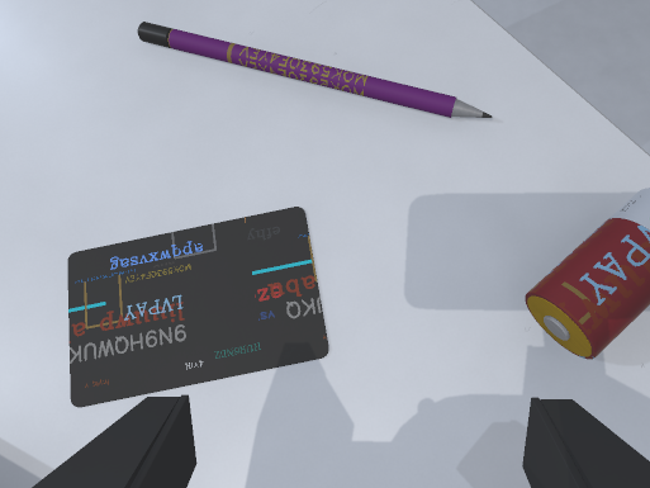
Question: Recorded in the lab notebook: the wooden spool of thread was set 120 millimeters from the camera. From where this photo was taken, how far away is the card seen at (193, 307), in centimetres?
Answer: 18.1cm.

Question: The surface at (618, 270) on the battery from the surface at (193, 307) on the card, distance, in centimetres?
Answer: 13.3cm.

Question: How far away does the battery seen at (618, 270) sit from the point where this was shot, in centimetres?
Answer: 14.2cm.

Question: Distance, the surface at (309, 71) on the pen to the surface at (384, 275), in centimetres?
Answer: 8.2cm.

